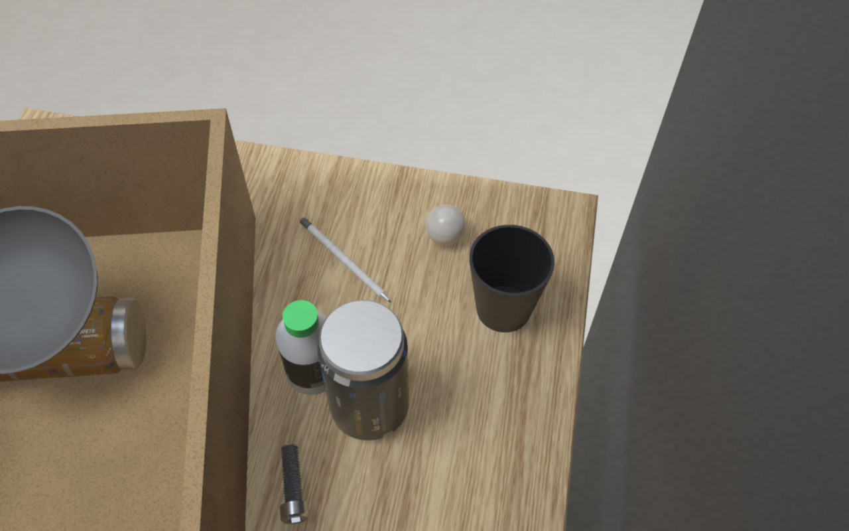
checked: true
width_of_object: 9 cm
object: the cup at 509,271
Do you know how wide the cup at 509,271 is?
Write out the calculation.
Real size = 9.0 cm (given)
Answer: 9.0 cm
